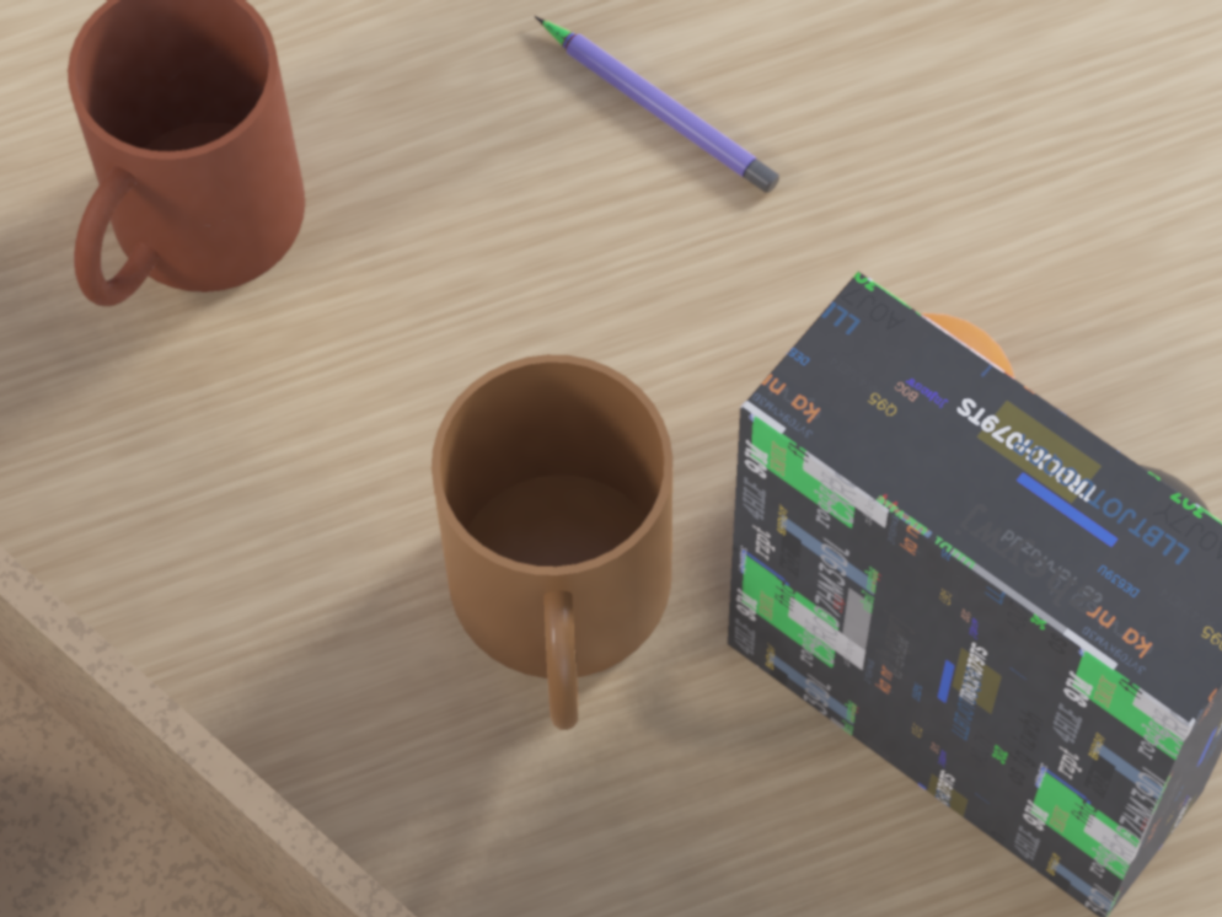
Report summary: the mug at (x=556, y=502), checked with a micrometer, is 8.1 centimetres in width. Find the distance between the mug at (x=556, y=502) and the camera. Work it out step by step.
True size = 8.1 cm, as given
Edge pixels: (441, 542), (671, 542)
Size in the image = 671 − 441 = 230 px
Focal length ≈ 3330 px
Distance = focal length × true size ÷ size in the image = 3330 × 8.1 ÷ 230 = 117.3 cm
